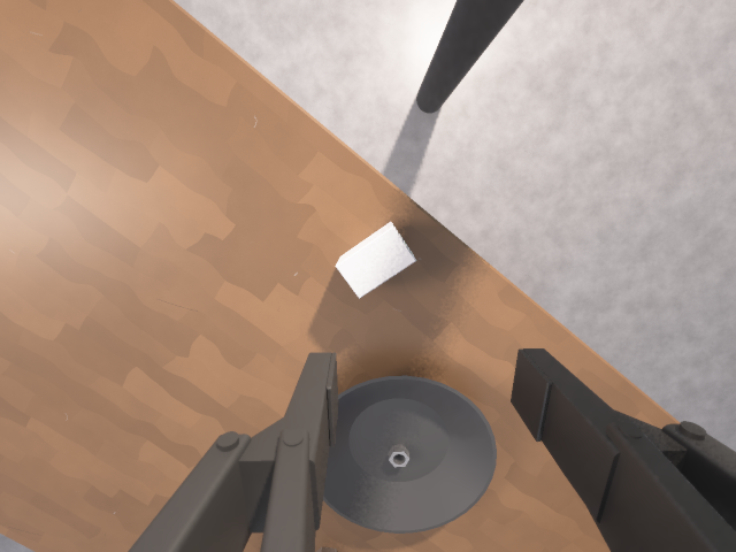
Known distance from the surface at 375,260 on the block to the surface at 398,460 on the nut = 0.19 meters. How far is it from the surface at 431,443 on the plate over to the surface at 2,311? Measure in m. 0.38 meters.
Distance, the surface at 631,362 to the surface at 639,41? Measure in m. 1.115 meters.
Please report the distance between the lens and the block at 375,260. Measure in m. 0.218 meters.
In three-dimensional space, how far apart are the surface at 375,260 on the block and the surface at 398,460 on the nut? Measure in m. 0.19 meters.
